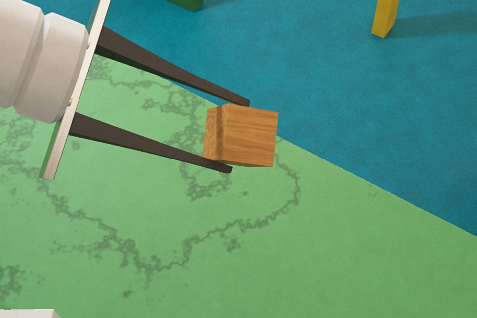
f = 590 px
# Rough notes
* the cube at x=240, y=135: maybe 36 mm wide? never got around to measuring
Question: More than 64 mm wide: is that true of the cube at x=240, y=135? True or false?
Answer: false

